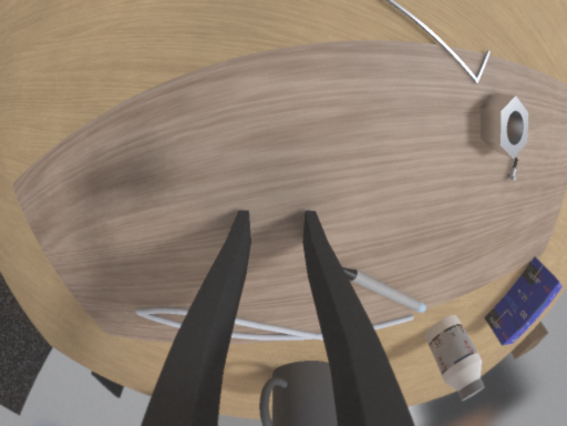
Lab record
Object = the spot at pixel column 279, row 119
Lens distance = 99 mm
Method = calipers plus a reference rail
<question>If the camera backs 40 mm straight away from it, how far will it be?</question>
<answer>139 mm</answer>
